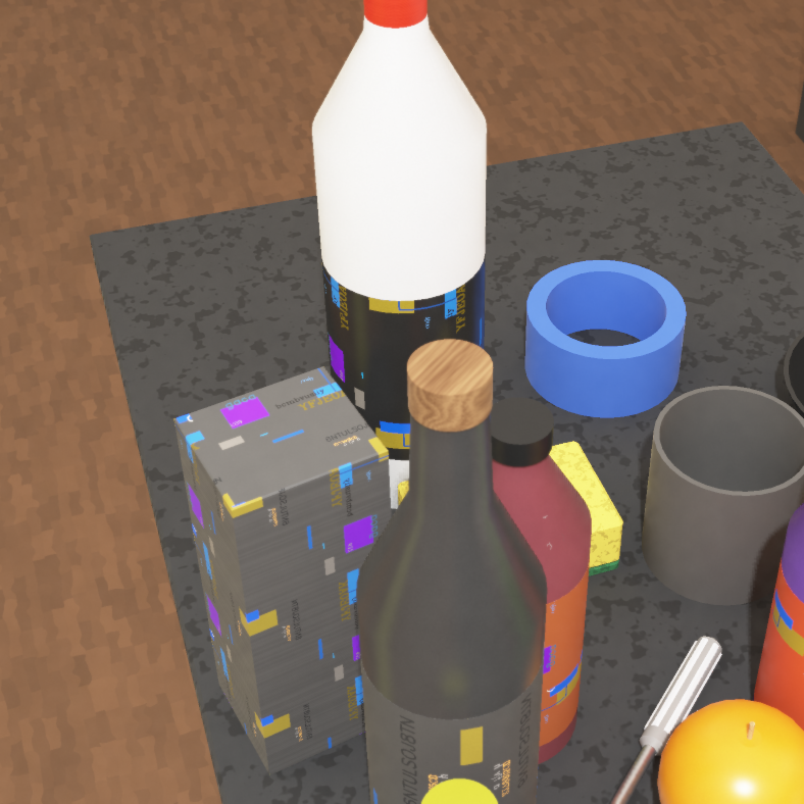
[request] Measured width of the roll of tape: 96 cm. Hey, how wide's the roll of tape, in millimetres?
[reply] I think there's been a mix-up: it looks like 96 mm, not 96 cm.
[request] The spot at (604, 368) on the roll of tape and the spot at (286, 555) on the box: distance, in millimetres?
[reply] I get 320 mm.
